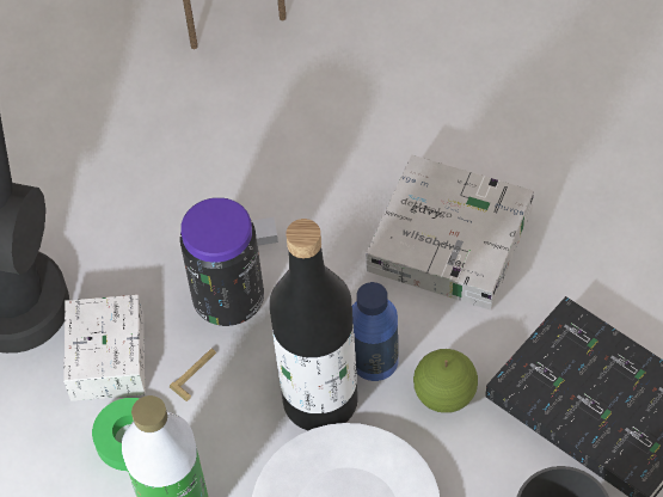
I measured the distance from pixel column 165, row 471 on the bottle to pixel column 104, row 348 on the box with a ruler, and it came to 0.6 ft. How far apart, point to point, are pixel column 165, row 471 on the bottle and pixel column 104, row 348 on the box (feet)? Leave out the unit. 0.6
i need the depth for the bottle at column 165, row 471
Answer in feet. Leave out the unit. 4
